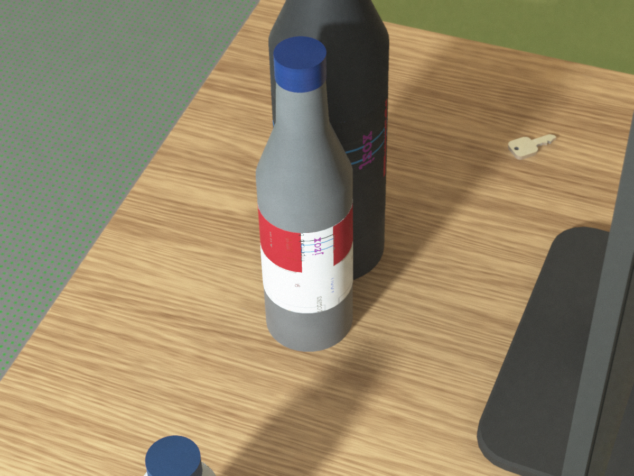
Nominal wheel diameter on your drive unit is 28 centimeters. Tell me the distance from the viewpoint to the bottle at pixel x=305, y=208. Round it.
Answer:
The bottle at pixel x=305, y=208 is at a depth of 80 centimeters.
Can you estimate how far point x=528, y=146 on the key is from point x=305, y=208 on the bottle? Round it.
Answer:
Straight-line distance, point x=305, y=208 on the bottle to point x=528, y=146 on the key: 29 centimeters.
